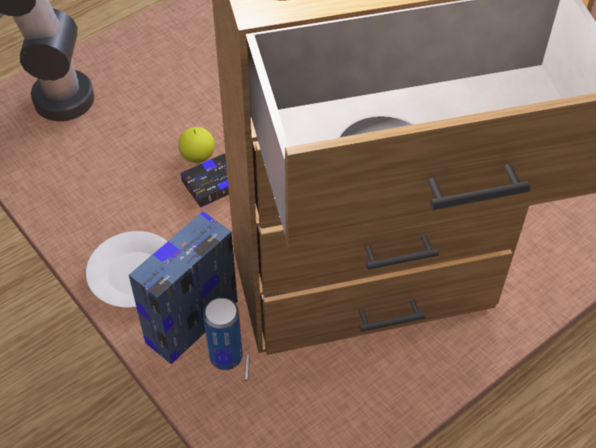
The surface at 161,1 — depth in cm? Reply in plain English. Roughly 308.3 cm from the viewpoint.
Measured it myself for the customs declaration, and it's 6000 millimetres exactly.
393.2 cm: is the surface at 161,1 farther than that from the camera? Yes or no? Yes.
